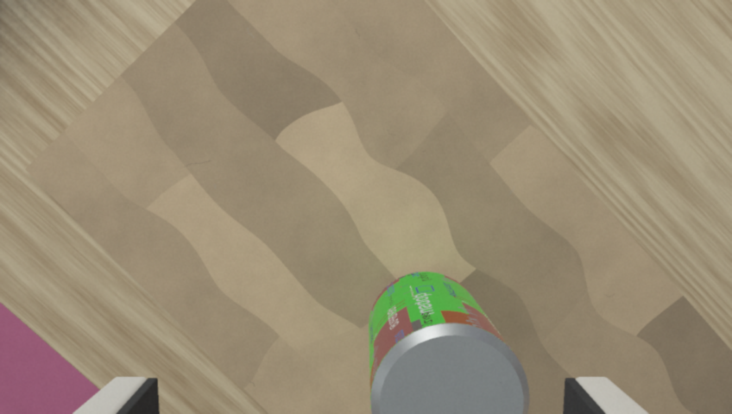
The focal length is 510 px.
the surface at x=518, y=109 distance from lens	32.8 cm.
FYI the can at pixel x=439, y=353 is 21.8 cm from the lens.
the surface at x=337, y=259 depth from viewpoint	31.9 cm.
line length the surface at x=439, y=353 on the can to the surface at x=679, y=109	22.3 cm.
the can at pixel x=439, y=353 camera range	21.8 cm.
